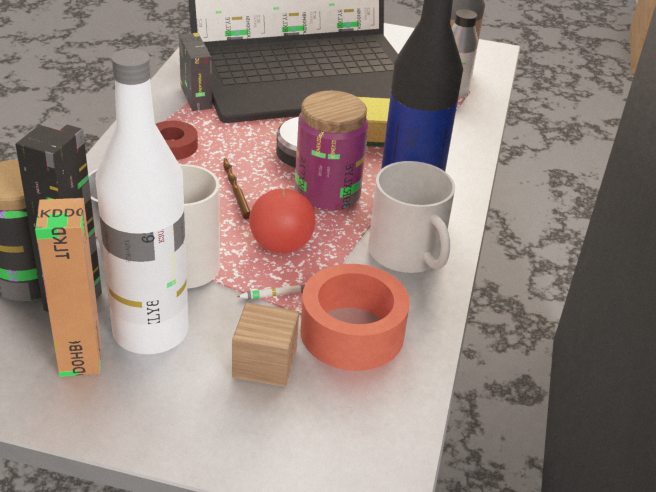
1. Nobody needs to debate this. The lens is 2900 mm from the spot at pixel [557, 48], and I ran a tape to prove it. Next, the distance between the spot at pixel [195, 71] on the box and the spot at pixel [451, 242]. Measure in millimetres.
around 420 mm
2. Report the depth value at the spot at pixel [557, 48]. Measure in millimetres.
2900 mm
